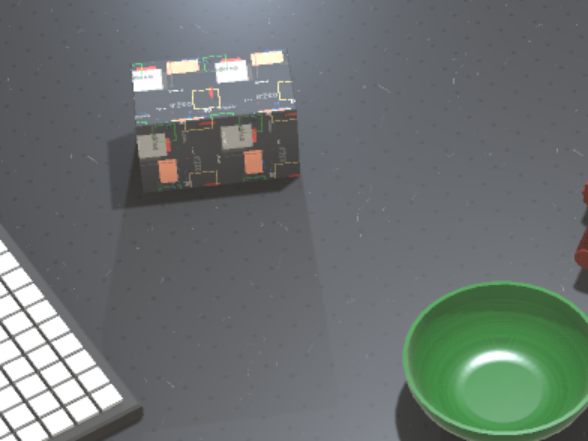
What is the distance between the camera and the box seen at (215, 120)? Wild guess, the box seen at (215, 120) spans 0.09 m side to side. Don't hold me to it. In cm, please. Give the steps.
Real span ≈ 11.7 cm
Edges: (137, 128), (295, 111)
Span in the image = √((295 − 137)² + (128 − 111)²) = 159 px
Focal length ≈ 2420 px
Depth = focal length × real span ÷ span in the image = 2420 × 11.7 ÷ 159 = 178.1 cm
